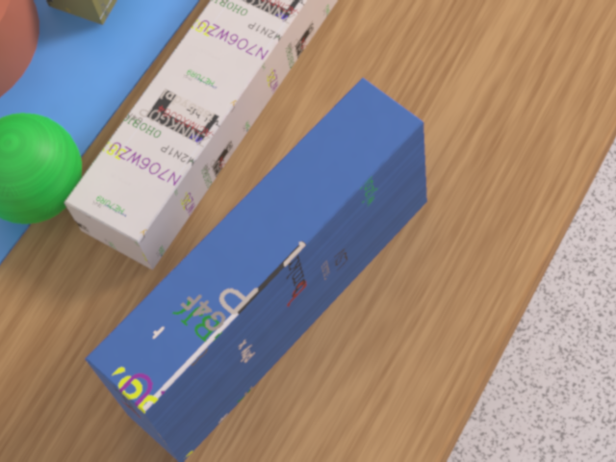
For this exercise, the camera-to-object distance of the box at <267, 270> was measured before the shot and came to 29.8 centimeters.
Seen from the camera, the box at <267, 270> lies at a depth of 29.8 centimeters.
